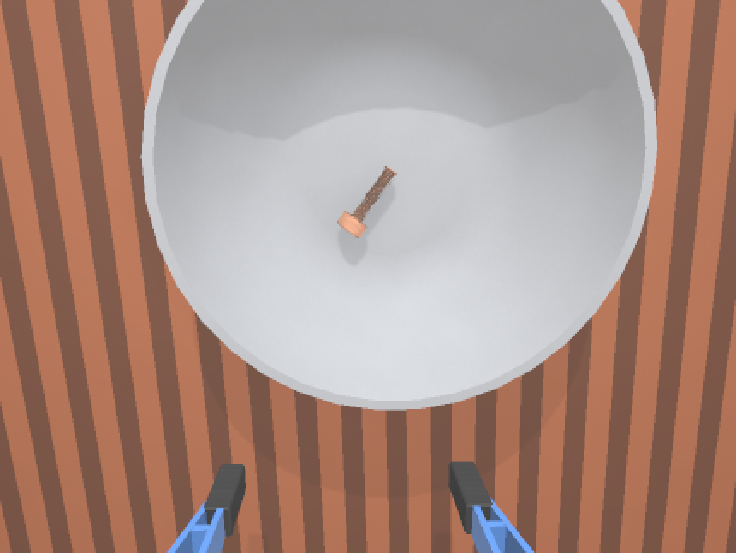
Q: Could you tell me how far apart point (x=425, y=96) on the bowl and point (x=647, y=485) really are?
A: 176 mm
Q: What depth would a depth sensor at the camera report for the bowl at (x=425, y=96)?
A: 146 mm
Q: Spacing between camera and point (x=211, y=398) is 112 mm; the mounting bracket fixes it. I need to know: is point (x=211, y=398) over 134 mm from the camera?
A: No
